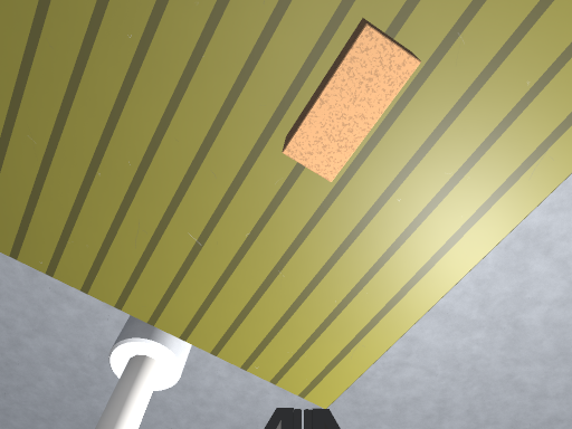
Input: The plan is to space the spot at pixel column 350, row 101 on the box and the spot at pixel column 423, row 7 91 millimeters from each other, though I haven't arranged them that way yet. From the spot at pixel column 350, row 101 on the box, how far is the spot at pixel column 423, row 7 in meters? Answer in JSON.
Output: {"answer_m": 0.093}
